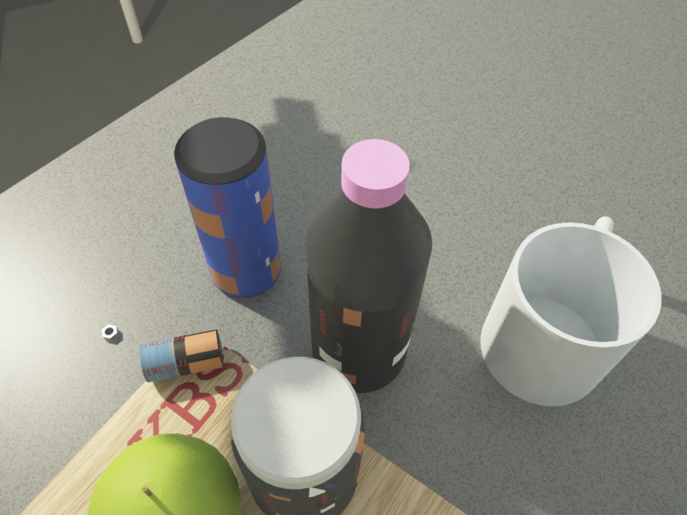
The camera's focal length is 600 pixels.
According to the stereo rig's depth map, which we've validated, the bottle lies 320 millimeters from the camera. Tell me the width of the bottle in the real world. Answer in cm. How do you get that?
Distance from the camera: about 32.0 cm (your figure)
Endpoints: (306, 266), (427, 266)
Size in pixels = 427 - 306 = 121 px
True size = distance from the camera * size in pixels / focal length = 32.0 * 121 / 600 = 6.5 cm
